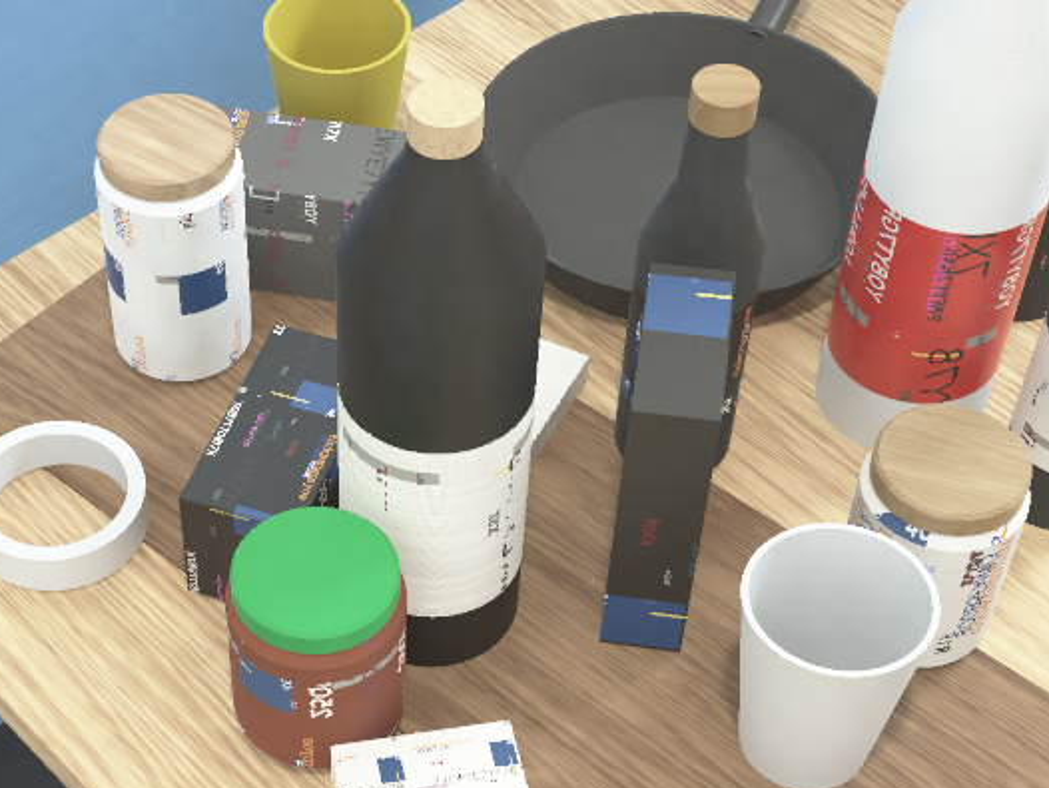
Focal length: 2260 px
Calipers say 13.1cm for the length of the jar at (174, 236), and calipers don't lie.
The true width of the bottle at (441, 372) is 7.2cm.
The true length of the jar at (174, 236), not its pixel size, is 13.1cm.
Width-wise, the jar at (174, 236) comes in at 6.1cm.
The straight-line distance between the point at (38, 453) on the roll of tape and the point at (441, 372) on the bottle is 26.5cm.
